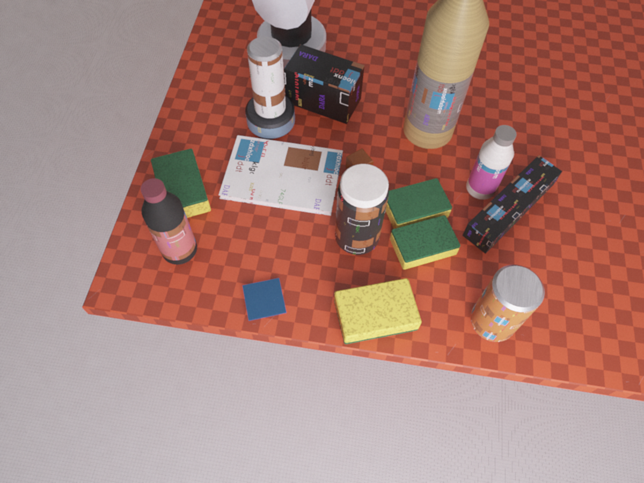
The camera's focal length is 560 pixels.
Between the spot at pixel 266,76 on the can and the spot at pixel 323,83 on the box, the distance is 11.2 cm.
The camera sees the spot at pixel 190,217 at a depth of 89.2 cm.
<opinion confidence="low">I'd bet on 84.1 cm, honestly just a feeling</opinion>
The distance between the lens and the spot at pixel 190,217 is 89.2 cm.
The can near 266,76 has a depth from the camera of 86.1 cm.
